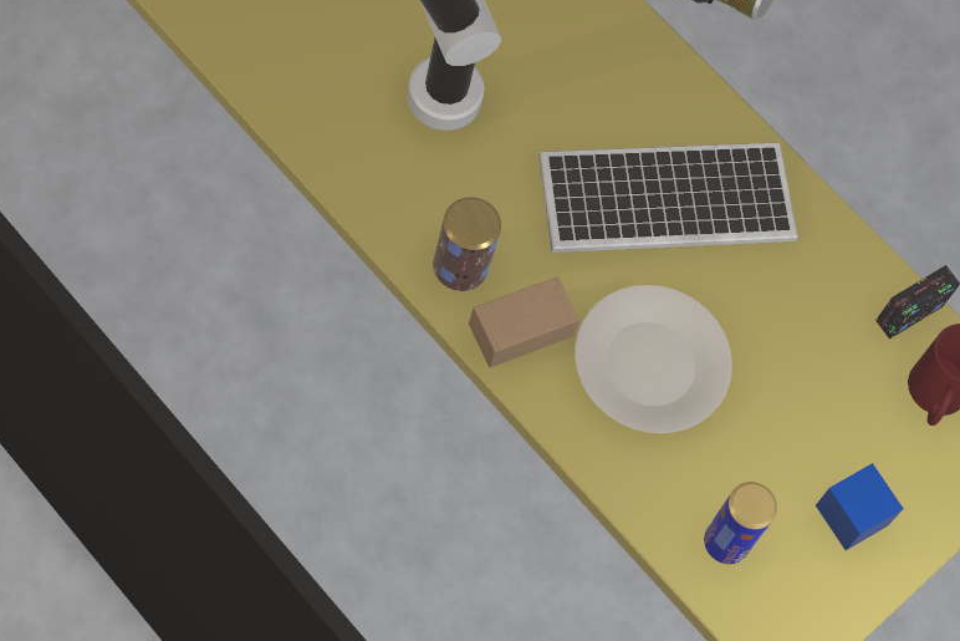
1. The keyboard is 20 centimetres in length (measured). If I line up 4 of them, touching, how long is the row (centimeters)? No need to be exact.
80 centimetres
